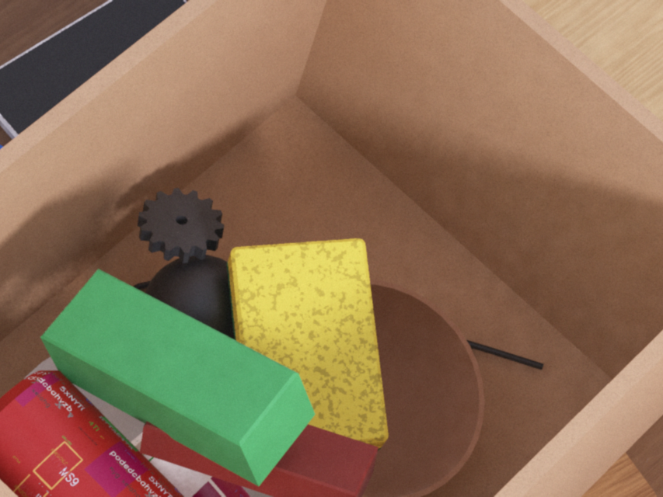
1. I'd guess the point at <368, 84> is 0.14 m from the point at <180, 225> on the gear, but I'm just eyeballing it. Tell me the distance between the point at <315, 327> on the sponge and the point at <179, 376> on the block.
Roughly 0.16 m.
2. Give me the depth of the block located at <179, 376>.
I'd say 1.3 m.
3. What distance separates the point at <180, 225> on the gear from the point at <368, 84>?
~0.16 m
